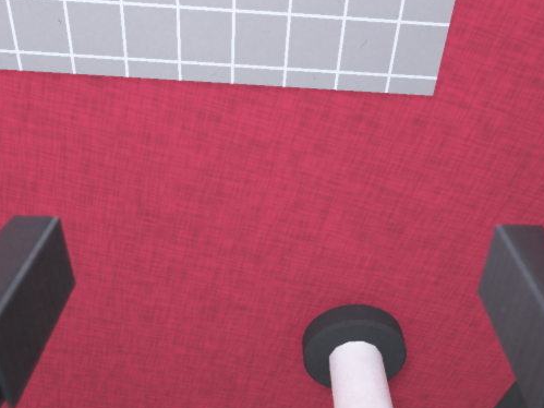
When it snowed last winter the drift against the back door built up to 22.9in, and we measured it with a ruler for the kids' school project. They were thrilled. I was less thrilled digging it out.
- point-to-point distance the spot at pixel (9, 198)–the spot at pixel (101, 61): 5.3in.
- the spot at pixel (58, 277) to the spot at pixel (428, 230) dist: 14.3in.
